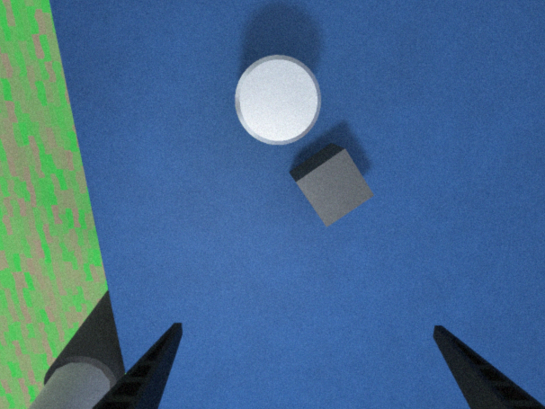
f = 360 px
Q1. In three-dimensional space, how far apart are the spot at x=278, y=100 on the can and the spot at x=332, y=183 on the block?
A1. 11.5 cm

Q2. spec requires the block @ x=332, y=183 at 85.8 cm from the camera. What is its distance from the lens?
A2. 37.6 cm

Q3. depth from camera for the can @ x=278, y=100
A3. 30.3 cm

